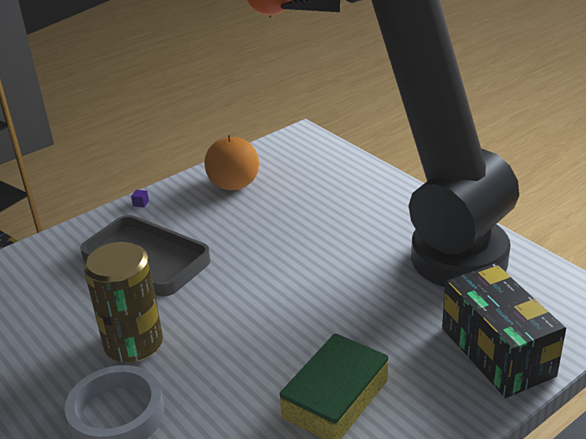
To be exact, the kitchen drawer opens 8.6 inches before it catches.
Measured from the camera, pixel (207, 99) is 119 inches away.
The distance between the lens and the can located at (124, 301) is 33.8 inches.
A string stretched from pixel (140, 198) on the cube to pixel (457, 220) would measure 18 inches.
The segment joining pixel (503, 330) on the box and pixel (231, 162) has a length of 18.6 inches.
